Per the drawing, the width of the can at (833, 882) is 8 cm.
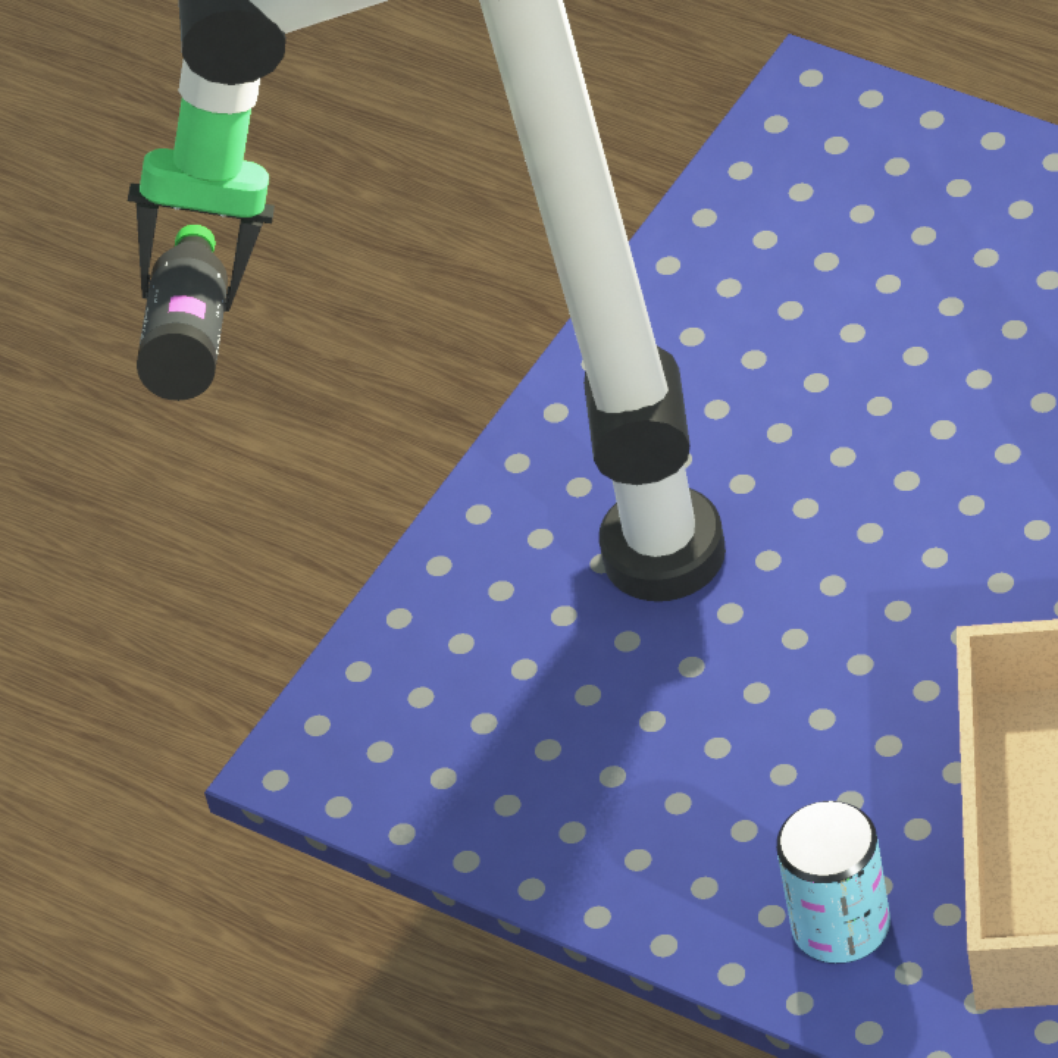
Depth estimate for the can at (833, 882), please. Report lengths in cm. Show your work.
Physical span = 8.0 cm (as stated)
Endpoints: (785, 890), (882, 873)
Span in the image = √((882 − 785)² + (890 − 873)²) = 98 px
Focal length ≈ 5440 px
Distance from the camera = focal length × physical span / span in the image = 5440 × 8.0 / 98 = 444.1 cm
